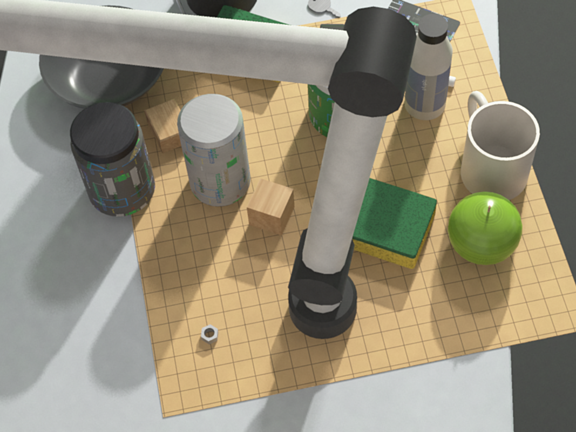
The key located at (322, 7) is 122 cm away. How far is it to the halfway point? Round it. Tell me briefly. Going by the figure you gave, it's 61 cm.
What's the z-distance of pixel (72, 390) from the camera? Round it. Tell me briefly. The range from the camera to pixel (72, 390) is 102 cm.
